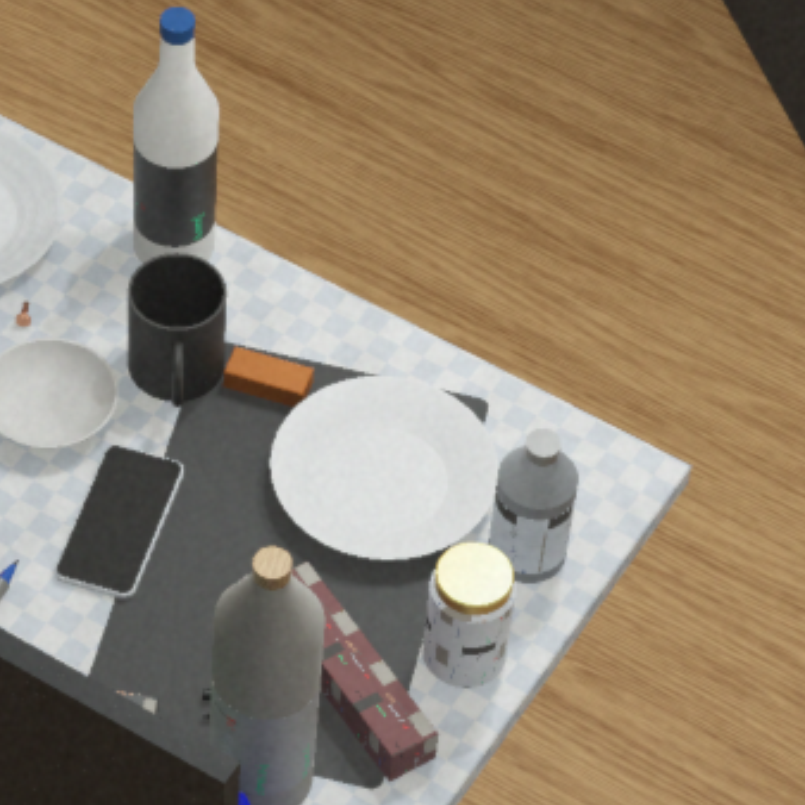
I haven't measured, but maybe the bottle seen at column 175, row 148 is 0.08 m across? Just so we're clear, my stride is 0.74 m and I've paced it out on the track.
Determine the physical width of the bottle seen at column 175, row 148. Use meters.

about 0.07m

